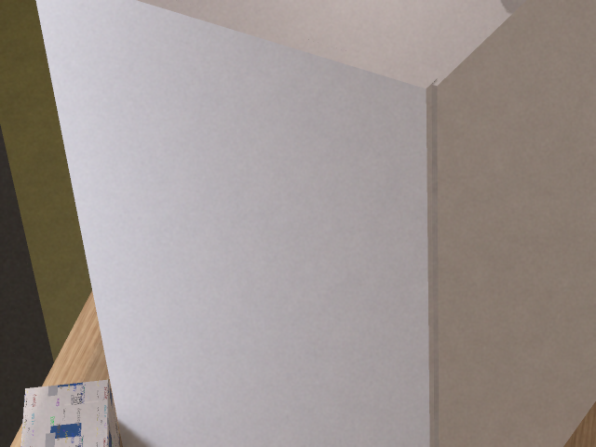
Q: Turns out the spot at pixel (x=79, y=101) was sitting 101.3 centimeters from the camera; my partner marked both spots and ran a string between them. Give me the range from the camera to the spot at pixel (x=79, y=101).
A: 101.3 centimeters
